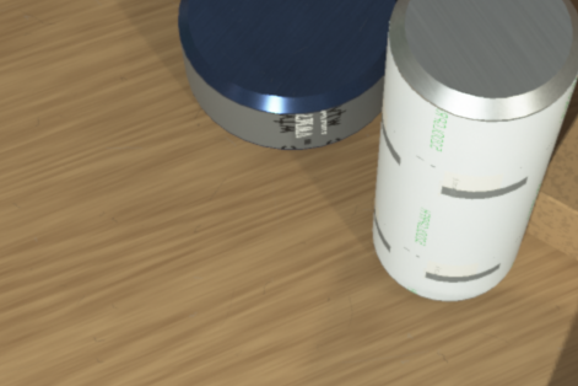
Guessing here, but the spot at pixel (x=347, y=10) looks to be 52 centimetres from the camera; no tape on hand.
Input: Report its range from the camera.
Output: ~44 centimetres.
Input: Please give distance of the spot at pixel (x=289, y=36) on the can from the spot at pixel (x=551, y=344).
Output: ~14.5 centimetres.
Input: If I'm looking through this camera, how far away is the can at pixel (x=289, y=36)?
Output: ~43.6 centimetres.
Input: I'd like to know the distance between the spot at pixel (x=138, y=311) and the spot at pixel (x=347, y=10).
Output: ~13.3 centimetres.
